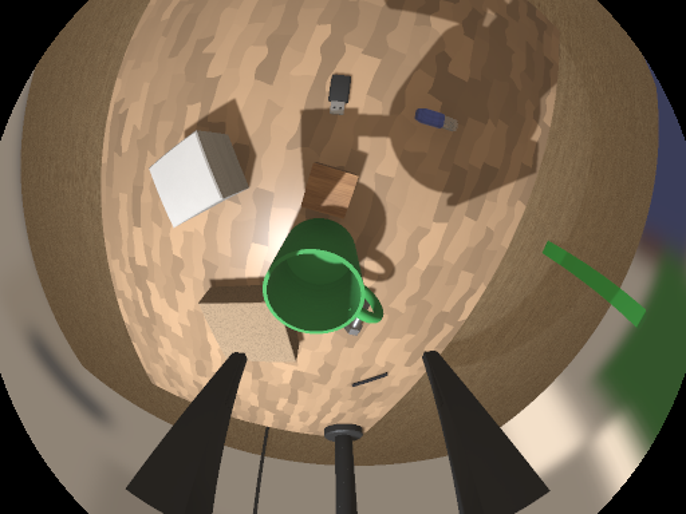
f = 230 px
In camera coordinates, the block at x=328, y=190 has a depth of 168 millimetres.
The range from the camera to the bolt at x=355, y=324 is 252 millimetres.
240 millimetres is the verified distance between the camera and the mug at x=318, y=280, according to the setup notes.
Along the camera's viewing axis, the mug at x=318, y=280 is 240 millimetres out.
